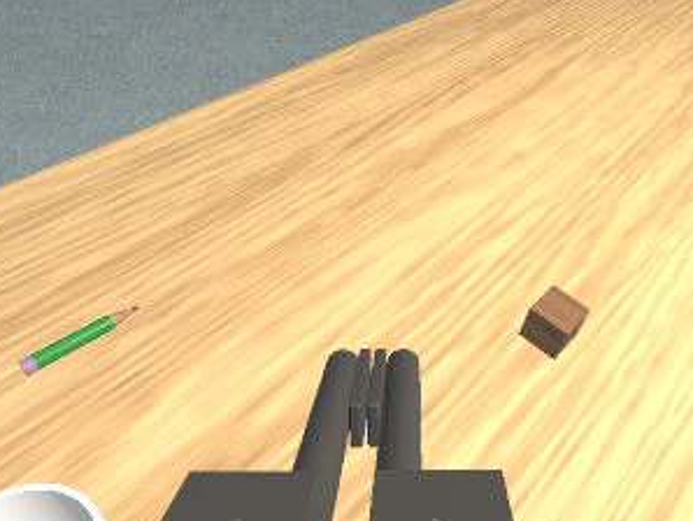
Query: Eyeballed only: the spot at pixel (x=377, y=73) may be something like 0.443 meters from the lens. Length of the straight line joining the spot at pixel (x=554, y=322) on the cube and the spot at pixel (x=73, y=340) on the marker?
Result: approx. 0.359 meters
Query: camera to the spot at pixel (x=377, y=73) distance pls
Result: approx. 0.753 meters
